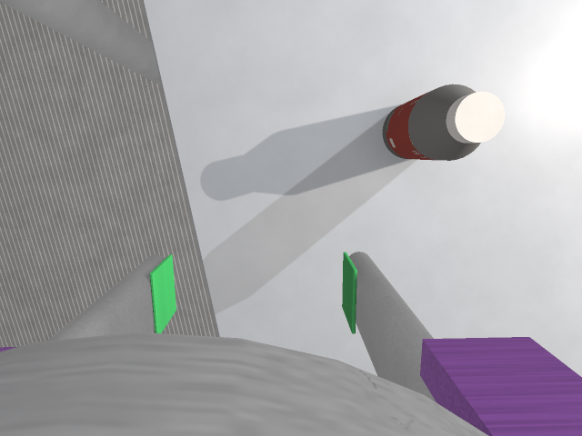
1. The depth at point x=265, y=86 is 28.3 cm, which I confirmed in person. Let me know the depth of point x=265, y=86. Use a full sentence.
Relative to the camera, point x=265, y=86 sits at a depth of 28.3 cm.
